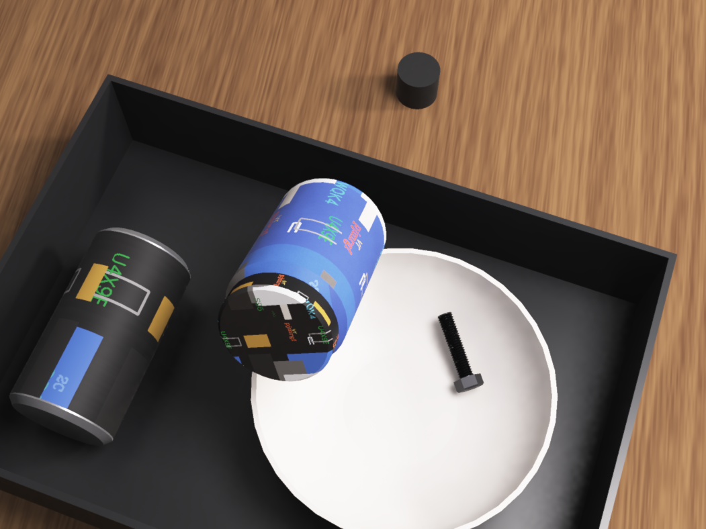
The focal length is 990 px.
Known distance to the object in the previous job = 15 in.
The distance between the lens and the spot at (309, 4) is 30.4 in.
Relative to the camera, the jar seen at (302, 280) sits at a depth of 19.8 in.
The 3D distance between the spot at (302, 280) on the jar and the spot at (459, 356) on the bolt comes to 6.3 in.
